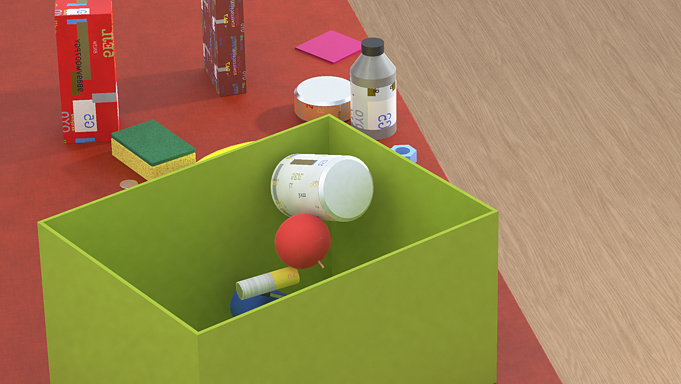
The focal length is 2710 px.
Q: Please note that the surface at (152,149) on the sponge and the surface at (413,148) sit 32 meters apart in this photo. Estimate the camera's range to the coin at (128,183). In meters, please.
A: 3.46 meters
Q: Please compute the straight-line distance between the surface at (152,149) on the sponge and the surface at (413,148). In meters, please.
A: Roughly 0.34 meters. The 32 meters figure must have the wrong number or unit.
